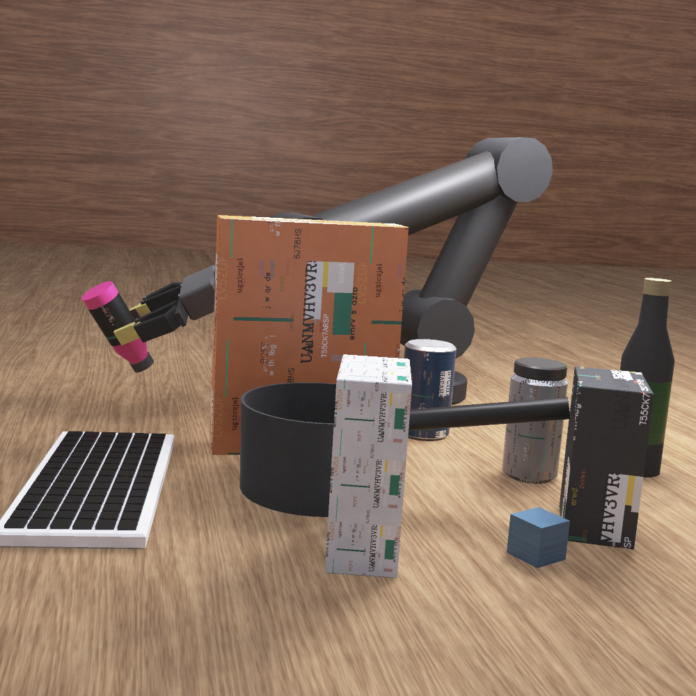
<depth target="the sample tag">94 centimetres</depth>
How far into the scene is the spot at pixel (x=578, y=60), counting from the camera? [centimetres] Around 370.6 centimeters.
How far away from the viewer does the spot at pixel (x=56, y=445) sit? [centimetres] Around 100.6 centimeters.
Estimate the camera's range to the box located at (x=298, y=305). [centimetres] Around 103.5 centimeters.
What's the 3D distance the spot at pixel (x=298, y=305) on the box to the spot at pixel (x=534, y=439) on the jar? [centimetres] Around 30.5 centimeters.
